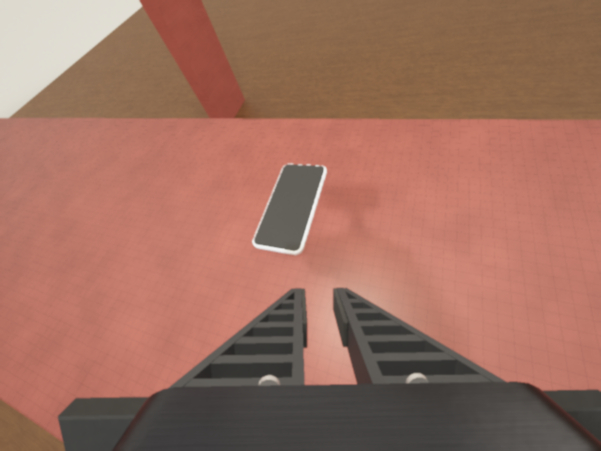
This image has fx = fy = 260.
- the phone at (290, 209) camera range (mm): 349
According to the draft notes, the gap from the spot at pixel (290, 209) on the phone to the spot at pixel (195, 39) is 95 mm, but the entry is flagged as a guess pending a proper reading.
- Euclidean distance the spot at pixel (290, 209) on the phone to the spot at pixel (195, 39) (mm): 1819
